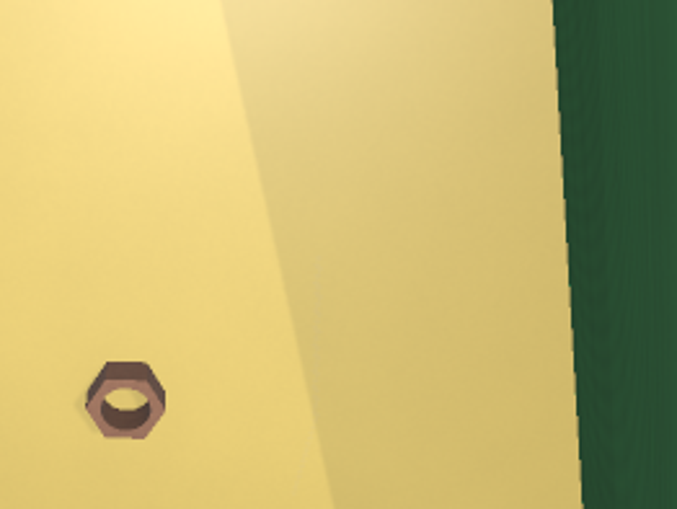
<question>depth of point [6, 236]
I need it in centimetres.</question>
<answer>11.9cm</answer>
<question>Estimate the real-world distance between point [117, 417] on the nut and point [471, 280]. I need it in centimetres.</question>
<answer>5.2cm</answer>
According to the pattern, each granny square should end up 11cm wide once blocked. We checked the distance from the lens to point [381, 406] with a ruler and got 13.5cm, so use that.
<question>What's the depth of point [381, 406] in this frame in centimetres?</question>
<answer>13.5cm</answer>
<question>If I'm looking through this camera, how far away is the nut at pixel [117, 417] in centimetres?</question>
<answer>12.6cm</answer>
